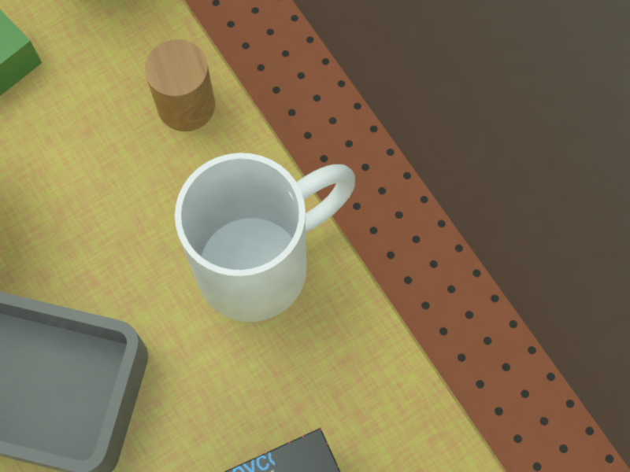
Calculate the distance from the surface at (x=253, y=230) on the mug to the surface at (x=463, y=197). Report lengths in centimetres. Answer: About 66.8 cm, straight-line.
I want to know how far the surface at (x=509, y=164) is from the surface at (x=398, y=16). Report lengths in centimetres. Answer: ~20 cm
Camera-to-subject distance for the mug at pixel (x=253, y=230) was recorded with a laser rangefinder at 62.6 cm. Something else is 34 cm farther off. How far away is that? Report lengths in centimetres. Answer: That would be 96.6 cm.
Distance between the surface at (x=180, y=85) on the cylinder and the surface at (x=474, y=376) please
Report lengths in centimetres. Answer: Straight line: 78 cm.
